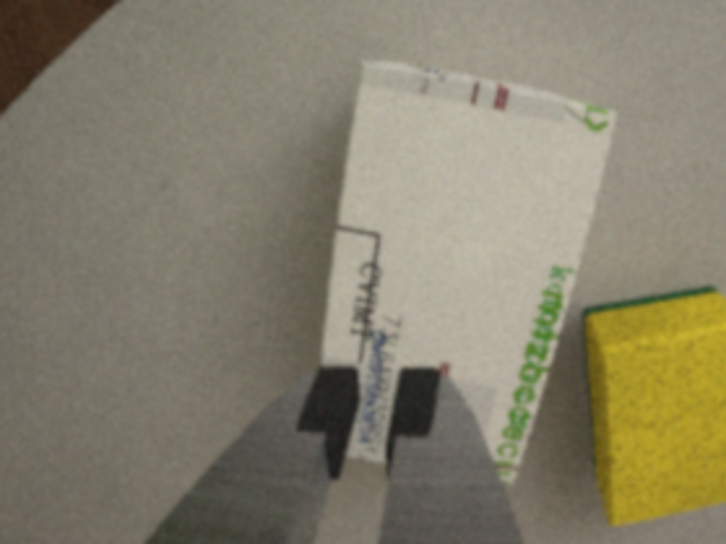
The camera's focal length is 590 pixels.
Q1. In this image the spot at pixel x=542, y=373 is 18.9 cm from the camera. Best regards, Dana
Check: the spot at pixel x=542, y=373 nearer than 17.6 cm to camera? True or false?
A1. False.

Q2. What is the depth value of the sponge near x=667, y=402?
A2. 20.8 cm.

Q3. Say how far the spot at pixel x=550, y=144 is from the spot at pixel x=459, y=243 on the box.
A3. 4.1 cm.

